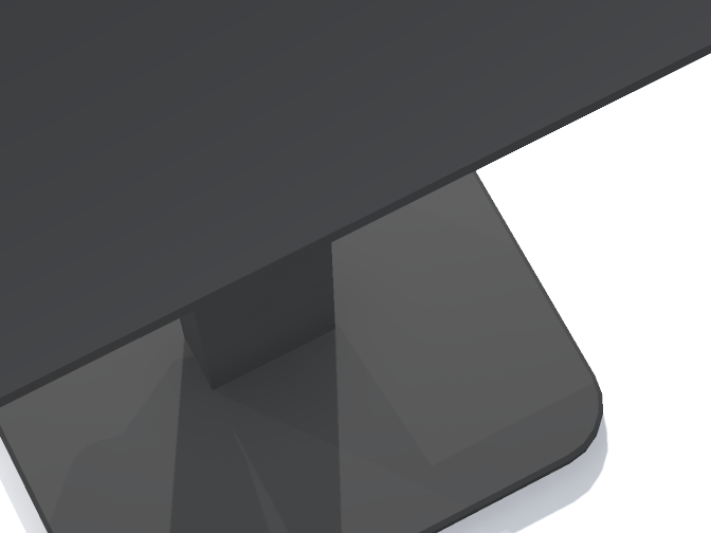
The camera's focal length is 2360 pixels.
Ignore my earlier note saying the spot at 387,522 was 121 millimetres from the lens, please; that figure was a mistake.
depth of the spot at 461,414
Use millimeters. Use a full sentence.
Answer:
The spot at 461,414 has a depth from the camera of 930 millimetres.
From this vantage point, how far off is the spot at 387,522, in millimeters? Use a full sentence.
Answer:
The camera sees the spot at 387,522 at a depth of 916 millimetres.
